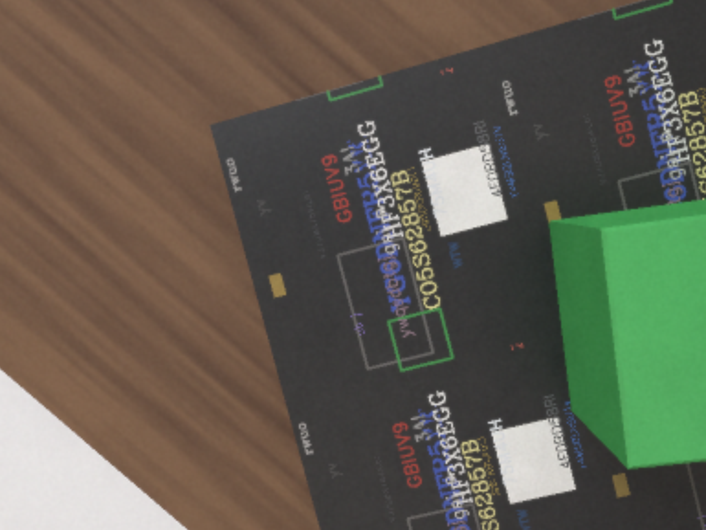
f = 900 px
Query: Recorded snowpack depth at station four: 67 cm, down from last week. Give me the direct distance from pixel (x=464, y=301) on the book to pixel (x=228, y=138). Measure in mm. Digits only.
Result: 75
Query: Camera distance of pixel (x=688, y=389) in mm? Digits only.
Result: 188
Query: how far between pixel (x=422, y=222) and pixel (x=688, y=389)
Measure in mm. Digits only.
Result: 78
